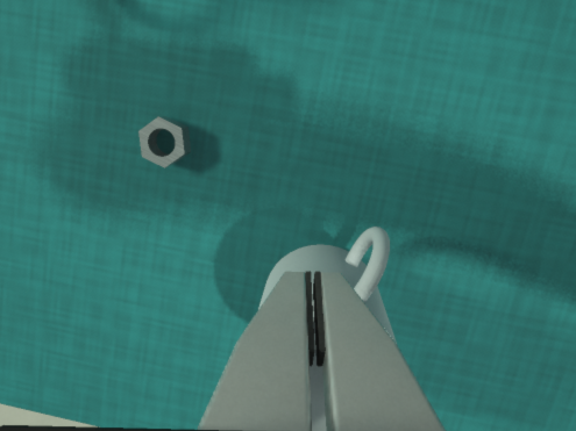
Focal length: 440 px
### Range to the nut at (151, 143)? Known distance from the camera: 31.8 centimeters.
31.8 centimeters

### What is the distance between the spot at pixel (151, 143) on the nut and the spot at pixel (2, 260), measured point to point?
About 17.1 centimeters

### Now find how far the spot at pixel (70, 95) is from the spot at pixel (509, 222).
About 34.1 centimeters

